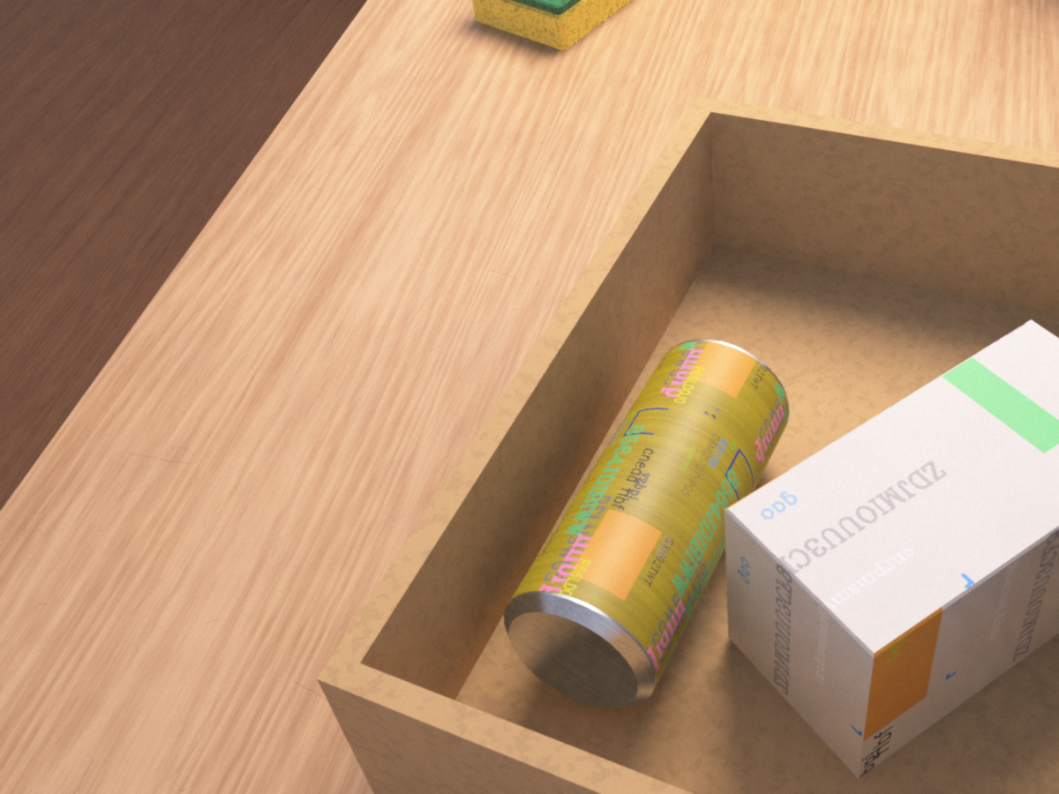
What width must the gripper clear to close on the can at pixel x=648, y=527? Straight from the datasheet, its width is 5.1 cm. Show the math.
True span = 5.1 cm (as stated)
Answer: 5.1 cm
